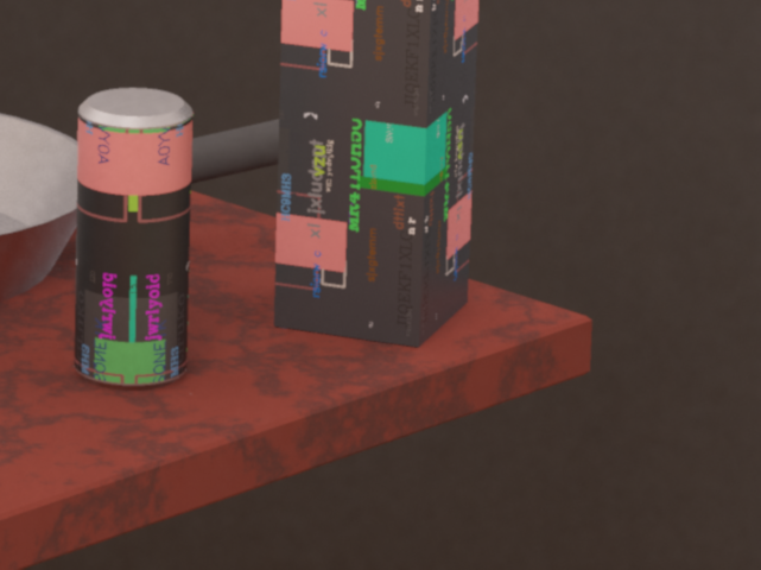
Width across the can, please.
0.05 m.

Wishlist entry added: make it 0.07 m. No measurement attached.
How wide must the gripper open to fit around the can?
0.05 m.

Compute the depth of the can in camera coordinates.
2.97 m.

